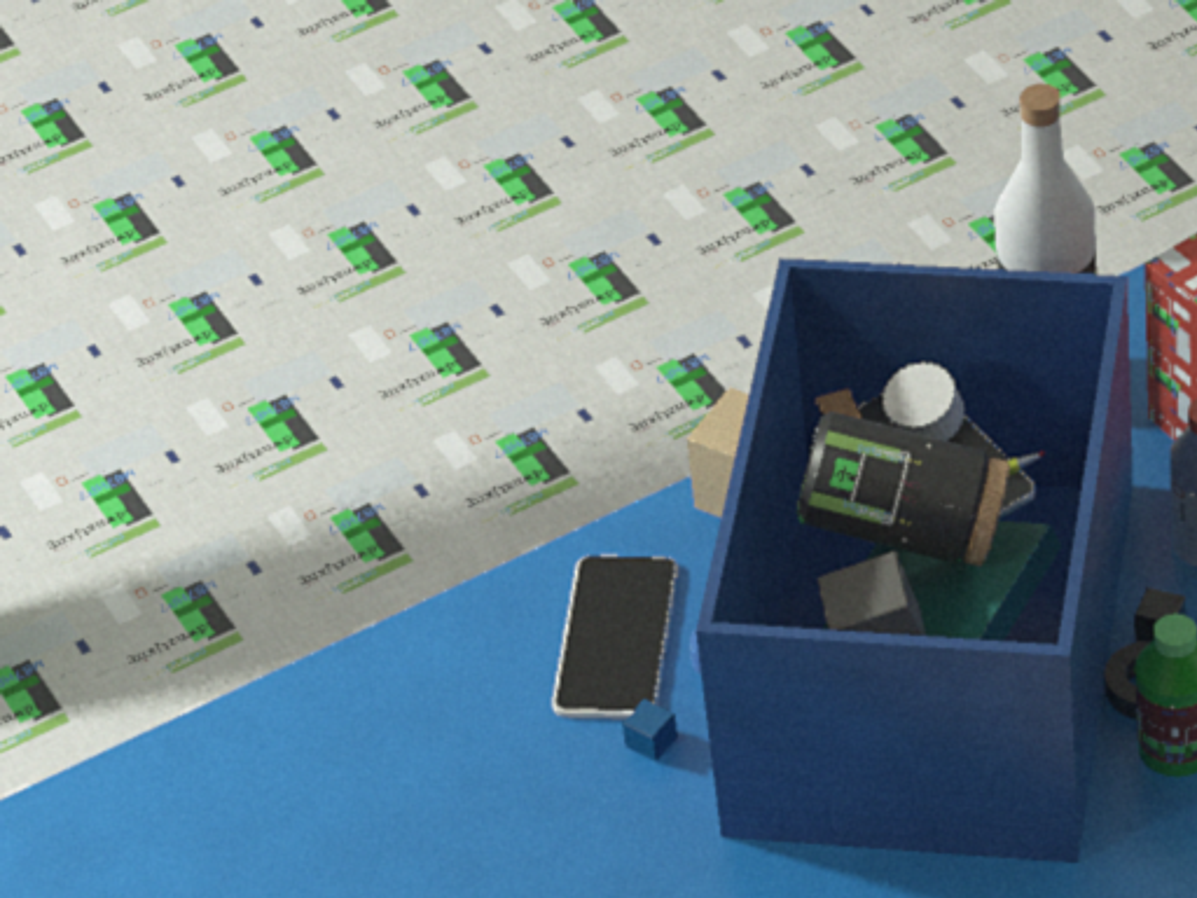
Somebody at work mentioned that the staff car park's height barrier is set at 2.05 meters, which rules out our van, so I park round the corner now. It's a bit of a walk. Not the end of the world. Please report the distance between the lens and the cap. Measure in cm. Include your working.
Actual span: about 6.0 cm
Edge pixels: (886, 389), (962, 409)
Span in the image = sqrt((962 - 886)^2 + (409 - 389)^2) = 79 px
Focal length: about 4900 px
Depth = focal length * actual span / span in the image = 4900 * 6.0 / 79 = 372.2 cm
